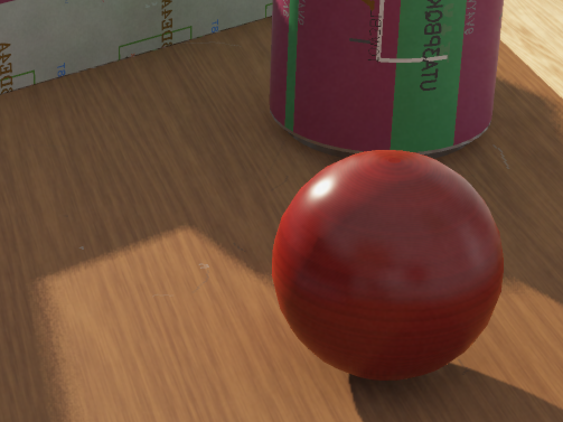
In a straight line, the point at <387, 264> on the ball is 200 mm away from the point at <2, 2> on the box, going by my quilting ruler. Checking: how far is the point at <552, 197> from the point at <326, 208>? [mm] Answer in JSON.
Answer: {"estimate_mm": 125}
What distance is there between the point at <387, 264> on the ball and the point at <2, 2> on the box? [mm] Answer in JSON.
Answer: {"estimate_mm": 200}
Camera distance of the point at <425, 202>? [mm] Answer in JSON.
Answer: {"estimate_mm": 348}
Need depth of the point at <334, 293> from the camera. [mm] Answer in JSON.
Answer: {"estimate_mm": 347}
